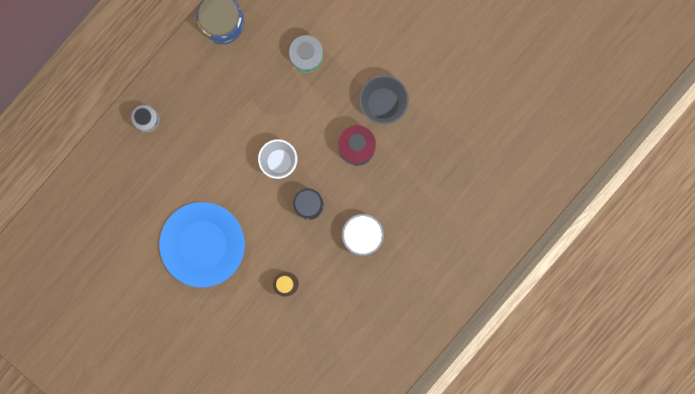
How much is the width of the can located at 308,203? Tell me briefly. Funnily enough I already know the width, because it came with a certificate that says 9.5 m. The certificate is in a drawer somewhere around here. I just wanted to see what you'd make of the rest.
I think there's been a mix-up: it looks like 0.05 m, not 9.5 m.
